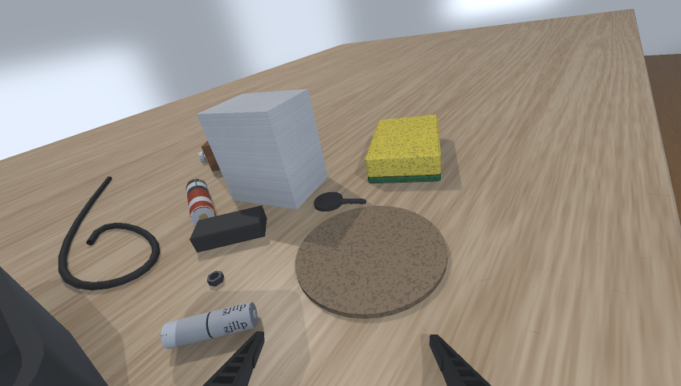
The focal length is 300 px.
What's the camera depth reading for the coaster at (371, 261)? 19.7 centimetres
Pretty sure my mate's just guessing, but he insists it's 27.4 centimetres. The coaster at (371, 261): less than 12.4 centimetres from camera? no
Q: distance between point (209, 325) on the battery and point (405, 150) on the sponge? 20.2 centimetres
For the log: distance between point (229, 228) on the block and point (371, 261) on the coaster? 11.7 centimetres
